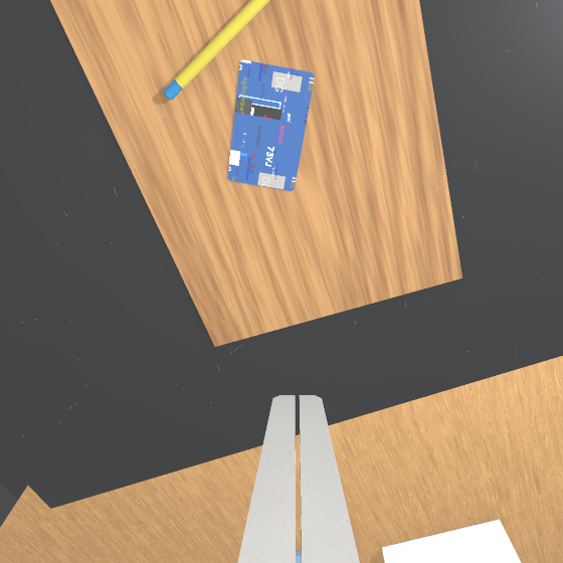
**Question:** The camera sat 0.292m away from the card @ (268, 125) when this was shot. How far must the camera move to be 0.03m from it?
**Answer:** 0.262m

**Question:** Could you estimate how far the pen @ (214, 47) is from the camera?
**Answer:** 0.266m

